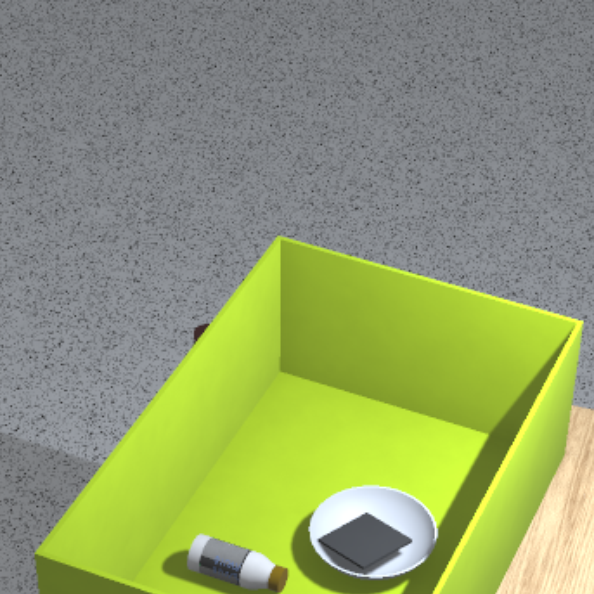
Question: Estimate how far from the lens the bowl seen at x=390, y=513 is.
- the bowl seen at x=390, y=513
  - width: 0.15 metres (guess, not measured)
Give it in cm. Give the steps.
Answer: True size ≈ 14.9 cm
Endpoints: (310, 533), (435, 533)
Size in the image = 435 - 310 = 125 px
Focal length ≈ 1910 px
Distance = focal length * true size / size in the image = 1910 * 14.9 / 125 = 227.7 cm
